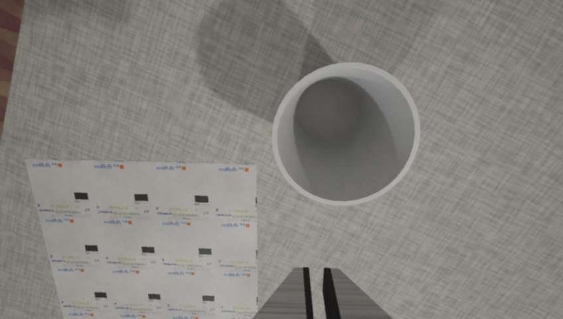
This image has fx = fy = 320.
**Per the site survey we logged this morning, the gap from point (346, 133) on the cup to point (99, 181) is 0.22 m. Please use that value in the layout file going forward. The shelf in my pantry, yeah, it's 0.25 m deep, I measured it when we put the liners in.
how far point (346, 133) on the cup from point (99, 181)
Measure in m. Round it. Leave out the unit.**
0.22

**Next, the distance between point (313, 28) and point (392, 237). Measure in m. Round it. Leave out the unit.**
0.2

